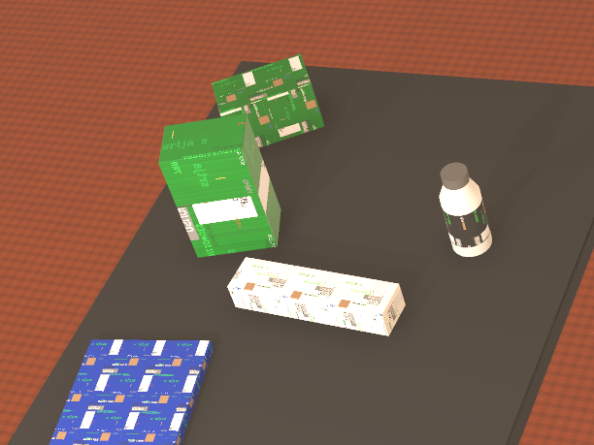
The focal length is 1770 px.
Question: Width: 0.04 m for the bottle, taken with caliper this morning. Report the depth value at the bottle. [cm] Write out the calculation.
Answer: True size ≈ 4.0 cm, as given
Endpoints: (443, 214), (483, 204)
Size in pixels = √((483 - 443)² + (214 - 204)²) = 41 px
Depth = focal length × true size / size in pixels = 1770 × 4.0 / 41 = 172.7 cm
